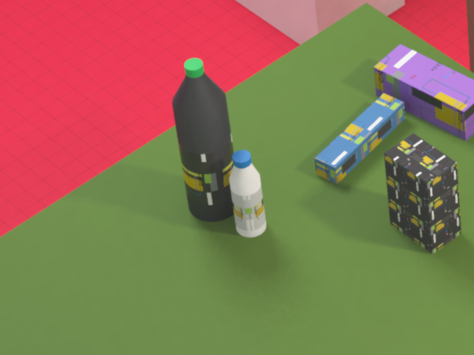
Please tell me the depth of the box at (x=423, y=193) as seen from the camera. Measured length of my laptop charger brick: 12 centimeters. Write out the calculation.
Real size ≈ 18.9 cm
Opposite edges: (418, 137), (428, 251)
Size in the image = √((428 - 418)² + (251 - 137)²) = 114 px
Focal length ≈ 2620 px
Distance from the camera = focal length · real size / size in the image = 2620 · 18.9 / 114 = 434.4 cm
